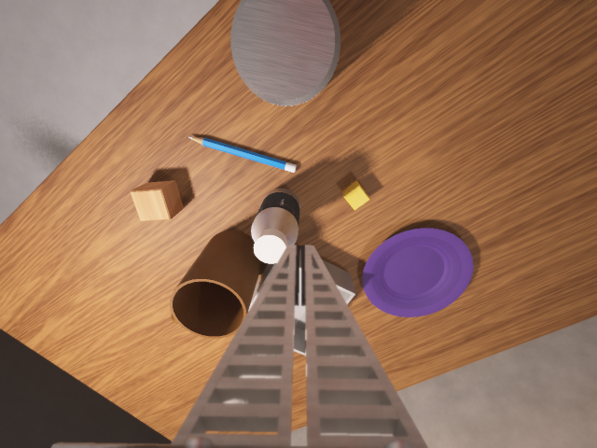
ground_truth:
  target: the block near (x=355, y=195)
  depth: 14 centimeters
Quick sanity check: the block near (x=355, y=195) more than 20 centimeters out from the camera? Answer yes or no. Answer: no
